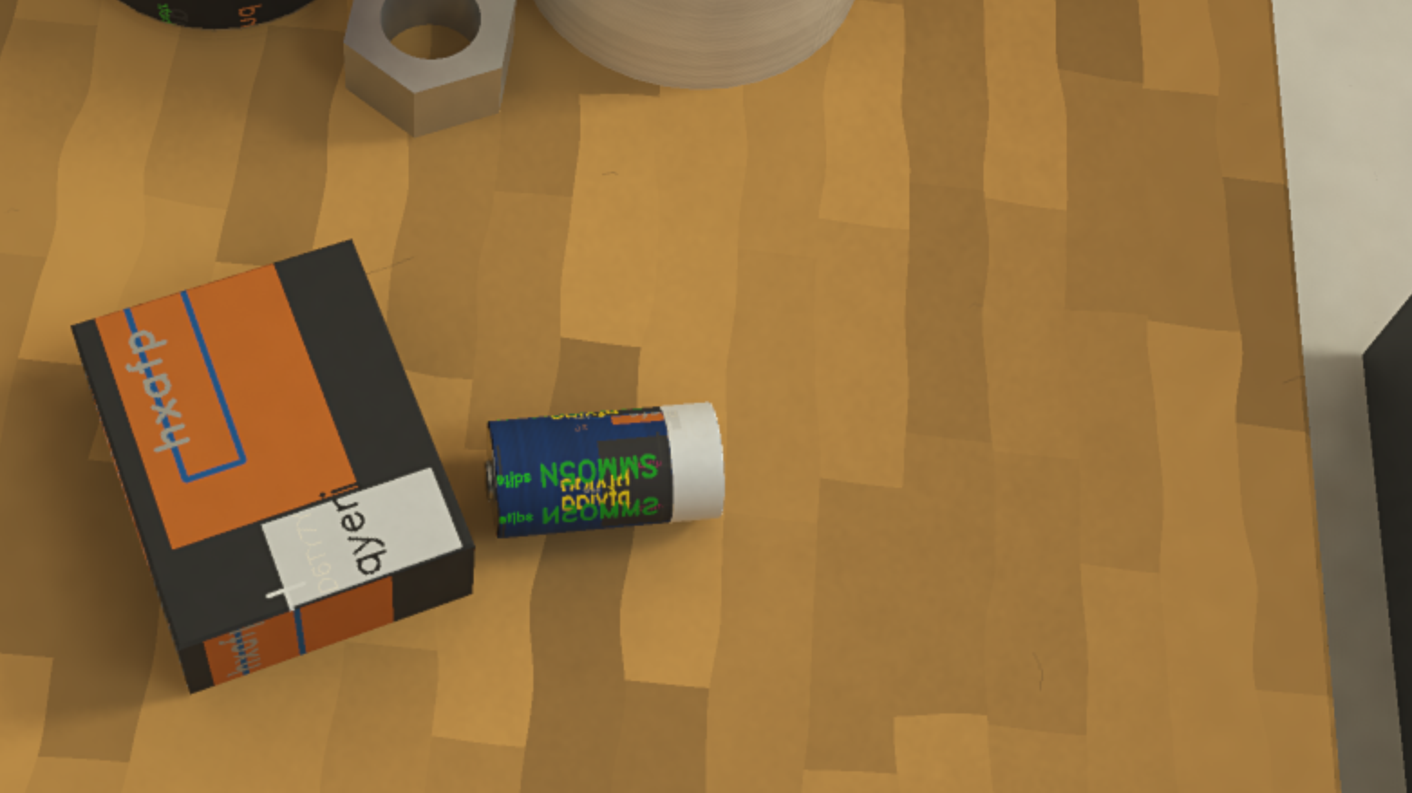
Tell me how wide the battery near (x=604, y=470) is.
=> 2.5 centimeters
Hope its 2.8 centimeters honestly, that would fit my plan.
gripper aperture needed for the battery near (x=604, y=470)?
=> 2.5 centimeters
